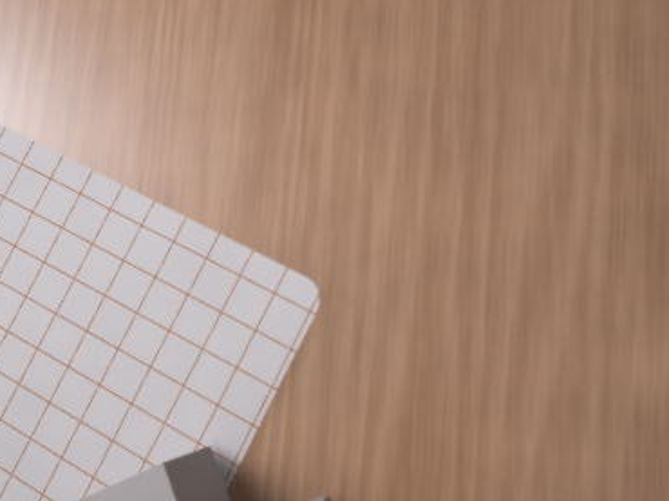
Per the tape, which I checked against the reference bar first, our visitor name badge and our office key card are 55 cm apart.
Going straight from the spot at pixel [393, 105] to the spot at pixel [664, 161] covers 9 cm.
